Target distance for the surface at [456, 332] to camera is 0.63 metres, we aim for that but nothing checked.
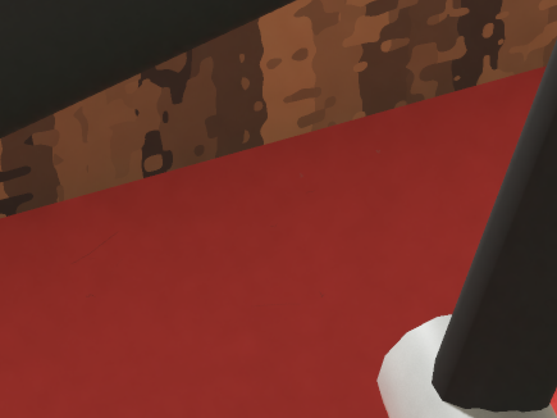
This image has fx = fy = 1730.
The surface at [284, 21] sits 1.188 metres from the camera.
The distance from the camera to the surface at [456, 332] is 0.722 metres.
